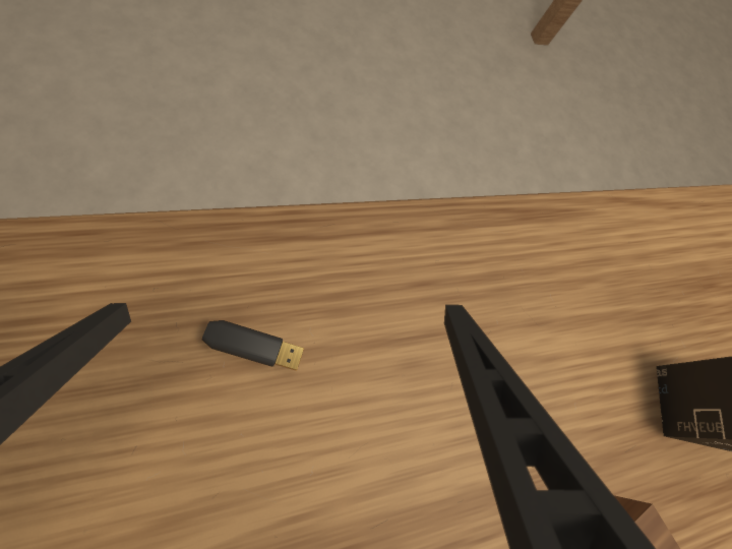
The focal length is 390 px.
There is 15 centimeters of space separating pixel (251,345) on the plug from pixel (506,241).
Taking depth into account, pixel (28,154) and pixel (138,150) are 19.3 centimeters apart.
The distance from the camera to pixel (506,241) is 22.5 centimeters.
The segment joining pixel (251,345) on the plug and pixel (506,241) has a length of 15 centimeters.
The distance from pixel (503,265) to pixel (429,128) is 92 centimeters.
